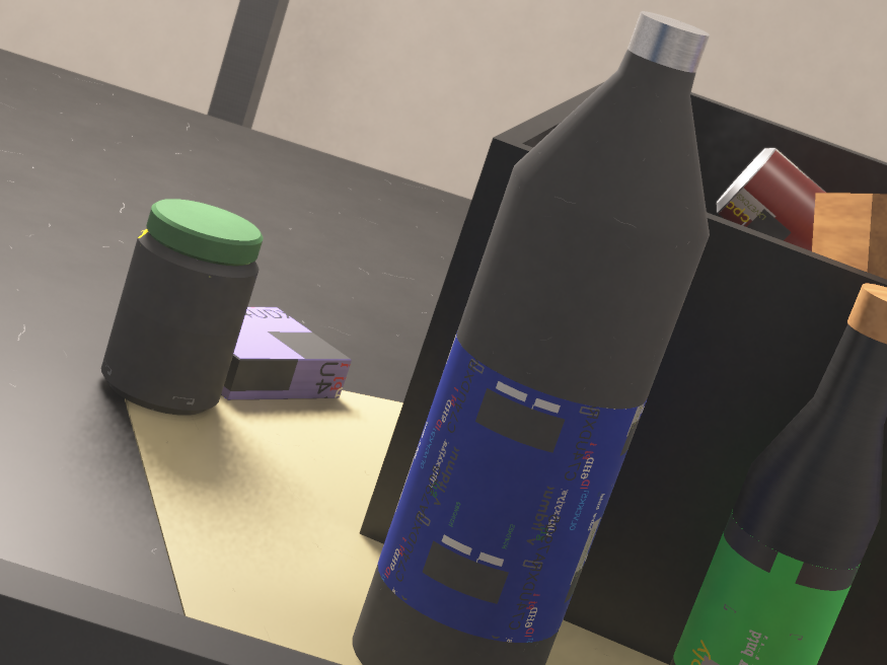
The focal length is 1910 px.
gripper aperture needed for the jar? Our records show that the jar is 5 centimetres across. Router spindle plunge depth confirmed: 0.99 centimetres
5 centimetres

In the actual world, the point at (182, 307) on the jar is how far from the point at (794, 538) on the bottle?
27.8 centimetres

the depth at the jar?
77.2 centimetres

